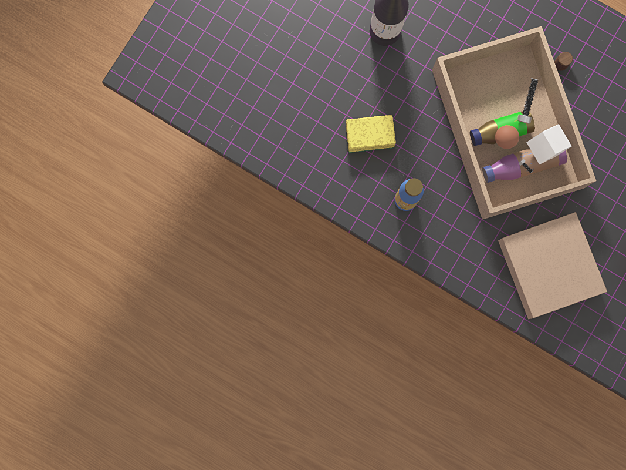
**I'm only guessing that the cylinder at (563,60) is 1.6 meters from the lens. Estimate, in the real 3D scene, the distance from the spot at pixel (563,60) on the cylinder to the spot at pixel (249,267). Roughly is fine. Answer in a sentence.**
The spot at pixel (563,60) on the cylinder and the spot at pixel (249,267) are 1 meter apart.

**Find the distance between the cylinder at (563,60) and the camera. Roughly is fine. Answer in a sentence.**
The z-distance from the camera to the cylinder at (563,60) is 1.8 meters.

